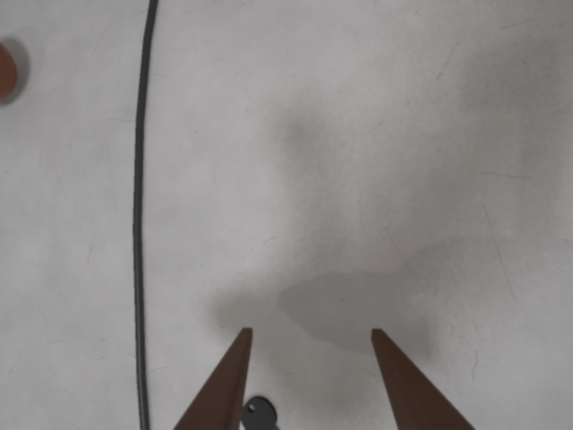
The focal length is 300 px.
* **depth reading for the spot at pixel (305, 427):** 15.5 cm
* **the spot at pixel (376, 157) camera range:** 16 cm
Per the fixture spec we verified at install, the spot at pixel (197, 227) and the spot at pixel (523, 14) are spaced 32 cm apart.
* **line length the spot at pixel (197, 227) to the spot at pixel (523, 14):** 32 cm
